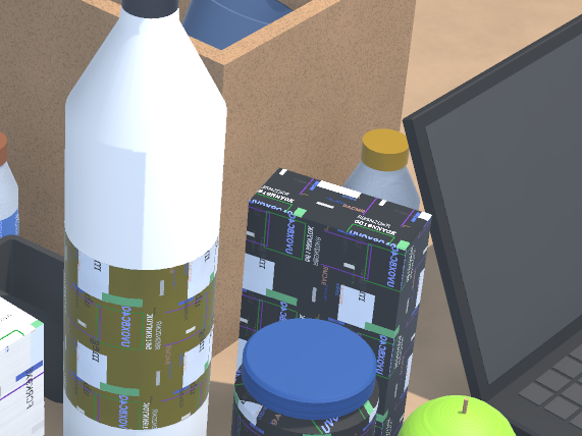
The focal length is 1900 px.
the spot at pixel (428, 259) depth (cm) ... 133.8
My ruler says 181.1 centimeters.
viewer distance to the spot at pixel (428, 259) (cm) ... 181.1
